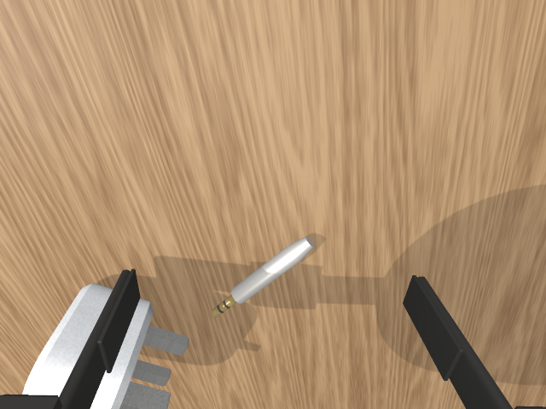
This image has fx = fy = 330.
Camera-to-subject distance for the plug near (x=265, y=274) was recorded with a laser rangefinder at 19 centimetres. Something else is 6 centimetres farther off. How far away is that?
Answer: 25 centimetres
